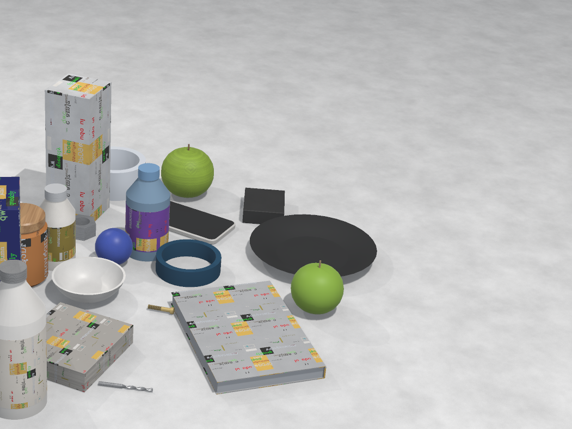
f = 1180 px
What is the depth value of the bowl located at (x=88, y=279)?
160 centimeters
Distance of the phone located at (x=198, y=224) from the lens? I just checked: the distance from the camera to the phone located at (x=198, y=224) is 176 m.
About 176 centimeters, going by the photo. Is 176 m a typo?
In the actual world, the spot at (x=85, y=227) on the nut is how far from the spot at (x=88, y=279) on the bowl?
12 centimeters
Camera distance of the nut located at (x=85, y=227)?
169 centimeters
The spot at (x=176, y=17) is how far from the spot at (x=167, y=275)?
112 centimeters
